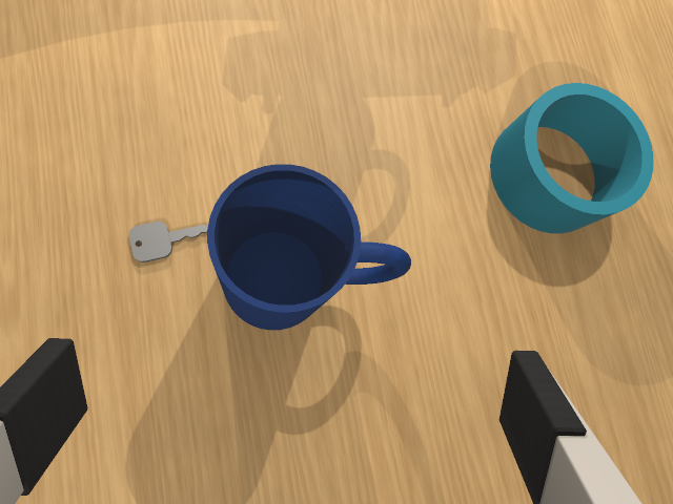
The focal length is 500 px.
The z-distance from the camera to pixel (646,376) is 35.1 cm.
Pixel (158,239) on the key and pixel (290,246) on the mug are 8.3 cm apart.
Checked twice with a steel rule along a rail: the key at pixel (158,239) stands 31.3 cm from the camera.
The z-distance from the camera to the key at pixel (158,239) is 31.3 cm.
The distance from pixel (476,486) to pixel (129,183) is 29.4 cm.
